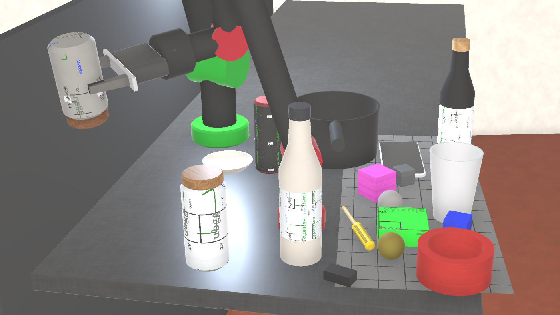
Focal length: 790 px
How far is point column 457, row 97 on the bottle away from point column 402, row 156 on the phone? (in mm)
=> 160 mm
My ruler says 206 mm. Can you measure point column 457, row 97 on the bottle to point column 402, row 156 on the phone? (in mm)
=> 206 mm
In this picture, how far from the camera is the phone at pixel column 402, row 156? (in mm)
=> 1886 mm
